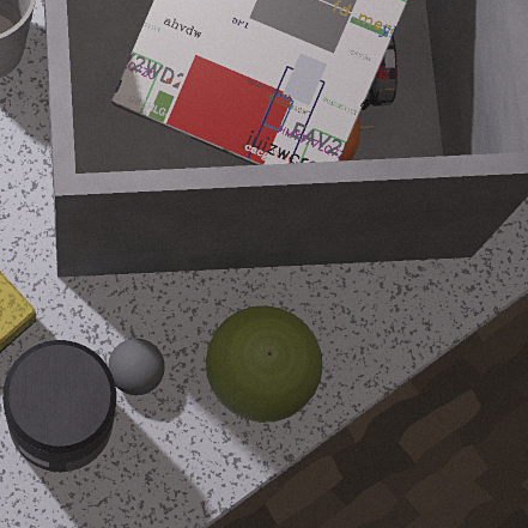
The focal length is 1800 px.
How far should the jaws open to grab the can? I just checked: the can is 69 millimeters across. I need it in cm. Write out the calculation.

True size = 6.9 cm (as stated)
So the width is 6.9 cm.
